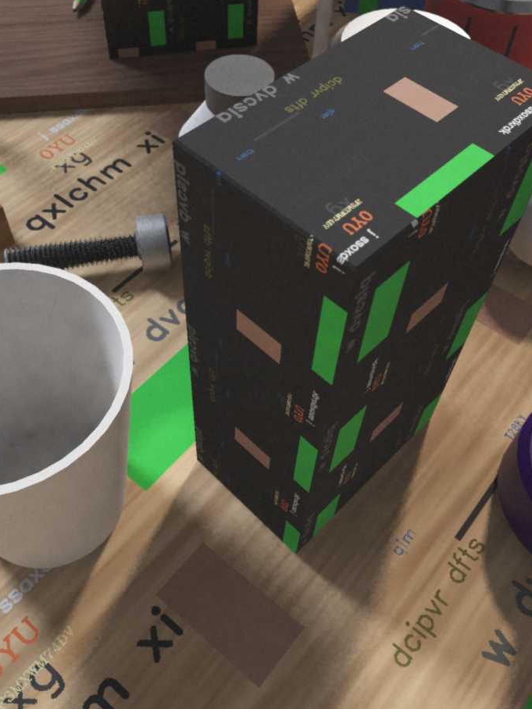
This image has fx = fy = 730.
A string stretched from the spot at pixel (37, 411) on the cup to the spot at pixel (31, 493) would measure 4.2 inches.
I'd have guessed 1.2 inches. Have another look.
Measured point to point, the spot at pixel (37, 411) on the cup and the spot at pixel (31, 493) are 4.2 inches apart.
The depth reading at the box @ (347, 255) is 6.4 inches.
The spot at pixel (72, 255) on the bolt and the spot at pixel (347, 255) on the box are 9.6 inches apart.
